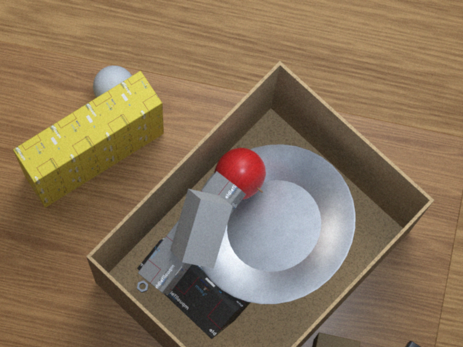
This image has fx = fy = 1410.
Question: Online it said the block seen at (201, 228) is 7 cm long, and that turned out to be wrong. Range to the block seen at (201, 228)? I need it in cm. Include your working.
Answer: Real span ≈ 10.4 cm
Edge pixels: (190, 264), (211, 193)
Span in the image = √((211 − 190)² + (264 − 193)²) = 74 px
Depth = focal length × real span / span in the image = 1410 × 10.4 / 74 = 198.2 cm
